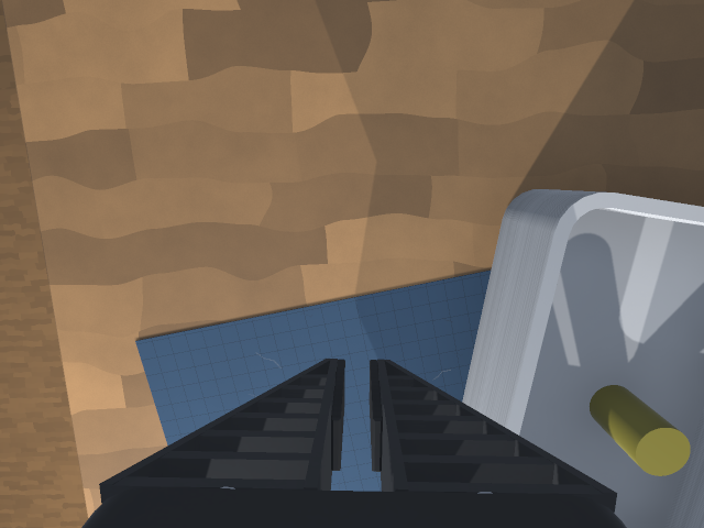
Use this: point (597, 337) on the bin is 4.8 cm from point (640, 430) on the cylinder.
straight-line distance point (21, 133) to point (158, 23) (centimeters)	64.5
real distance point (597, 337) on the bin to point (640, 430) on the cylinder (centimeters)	4.8
